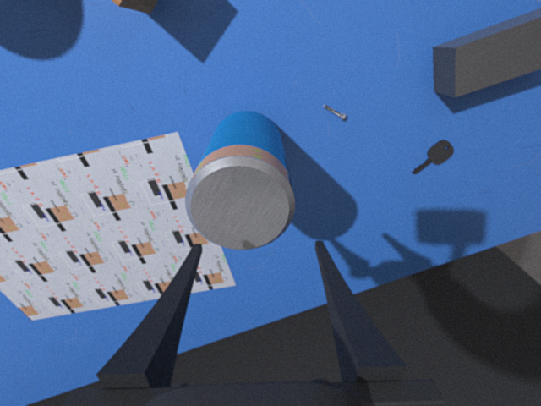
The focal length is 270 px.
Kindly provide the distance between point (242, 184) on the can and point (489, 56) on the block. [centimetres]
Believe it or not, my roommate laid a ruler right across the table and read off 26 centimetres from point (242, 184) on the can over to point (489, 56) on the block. 26
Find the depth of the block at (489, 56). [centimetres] 25.2
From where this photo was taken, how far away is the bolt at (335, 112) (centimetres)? 30.4
